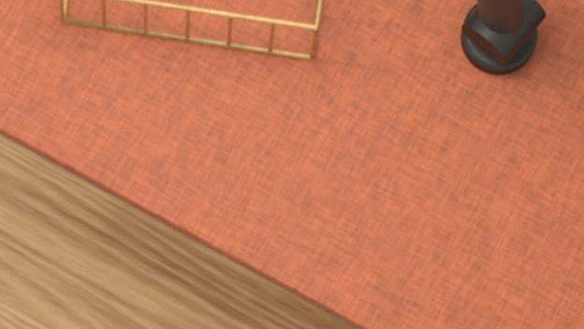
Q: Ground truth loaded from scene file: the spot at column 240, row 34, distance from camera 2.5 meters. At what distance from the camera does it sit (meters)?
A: 2.5 meters
